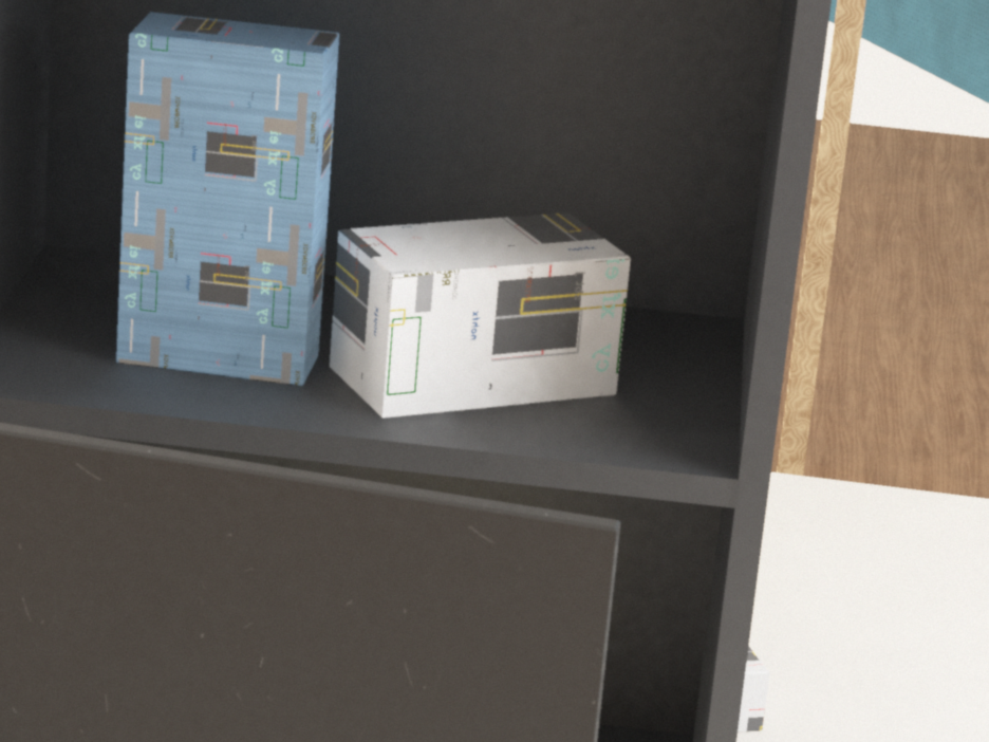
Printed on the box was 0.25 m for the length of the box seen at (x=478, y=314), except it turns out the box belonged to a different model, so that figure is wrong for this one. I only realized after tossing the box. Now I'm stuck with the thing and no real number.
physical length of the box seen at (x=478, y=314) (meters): 0.14
